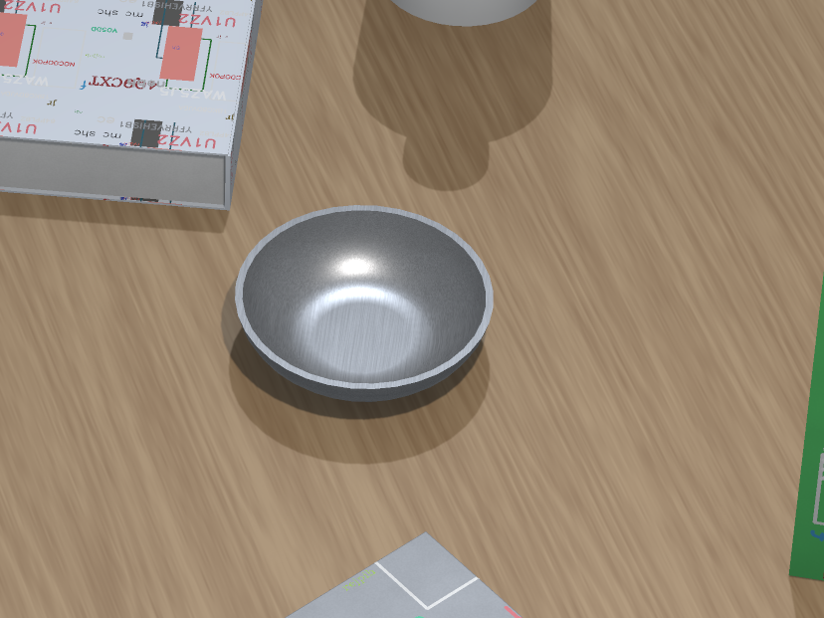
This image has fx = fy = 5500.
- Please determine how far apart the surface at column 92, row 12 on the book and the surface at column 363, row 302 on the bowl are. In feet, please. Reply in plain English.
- They're about 0.6 feet apart.
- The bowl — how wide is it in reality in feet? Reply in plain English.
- It's about 0.3 feet across.
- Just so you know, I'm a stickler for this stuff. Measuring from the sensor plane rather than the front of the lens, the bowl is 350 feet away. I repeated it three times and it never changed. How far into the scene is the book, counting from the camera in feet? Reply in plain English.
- It's 7.5 feet away.
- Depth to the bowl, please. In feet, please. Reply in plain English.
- 350 feet can't be right. It looks like about 7.3 feet.
